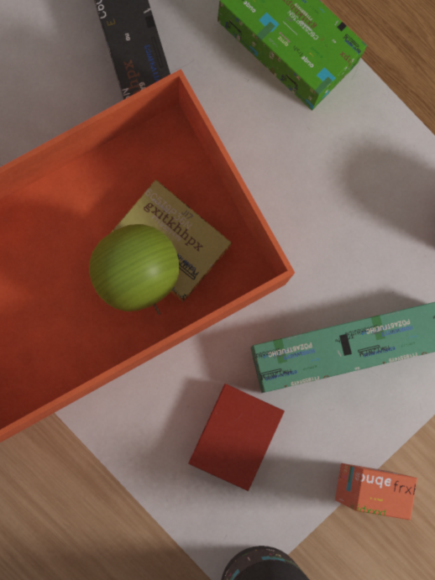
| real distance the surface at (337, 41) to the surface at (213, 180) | 0.6 feet |
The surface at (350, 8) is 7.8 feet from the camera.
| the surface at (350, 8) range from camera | 7.8 feet |
